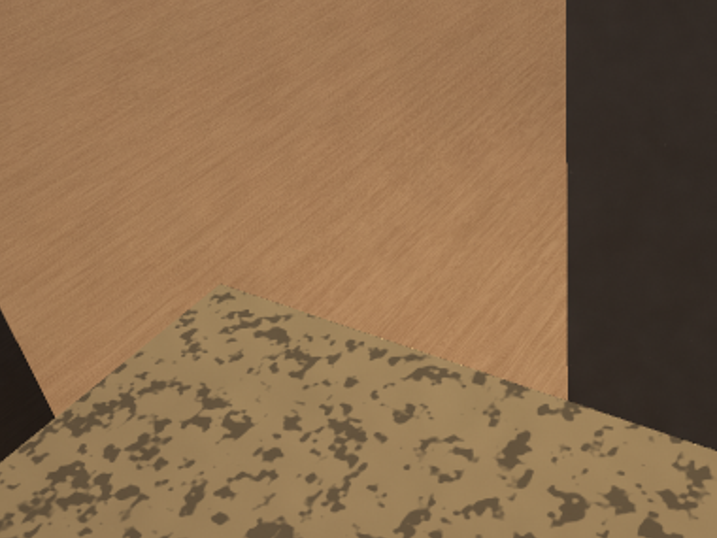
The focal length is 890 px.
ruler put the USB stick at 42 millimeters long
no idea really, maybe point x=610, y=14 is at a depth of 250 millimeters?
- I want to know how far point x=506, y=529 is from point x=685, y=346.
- about 456 millimeters
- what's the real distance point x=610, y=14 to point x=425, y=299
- about 1068 millimeters
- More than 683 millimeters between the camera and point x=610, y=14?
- no
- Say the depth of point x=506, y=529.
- about 222 millimeters
